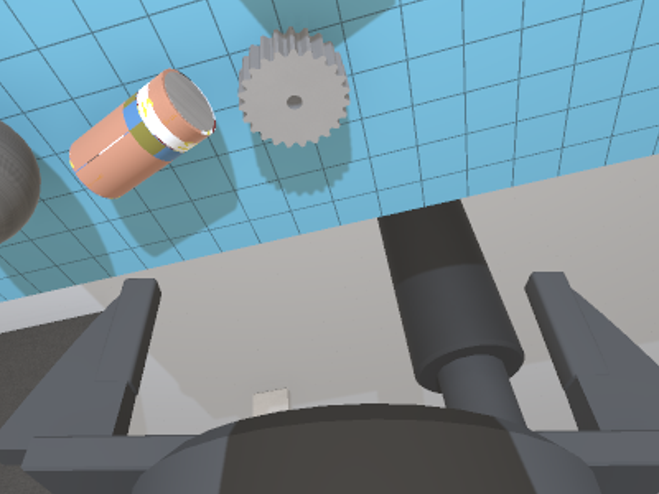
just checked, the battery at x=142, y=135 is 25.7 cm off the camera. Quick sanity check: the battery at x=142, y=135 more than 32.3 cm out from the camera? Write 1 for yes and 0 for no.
0
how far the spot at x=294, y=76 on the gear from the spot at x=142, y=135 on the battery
8.6 cm
